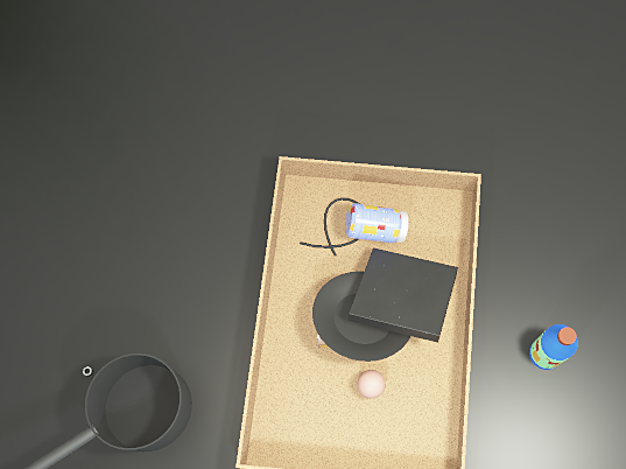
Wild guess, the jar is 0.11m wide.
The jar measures 0.07m across.
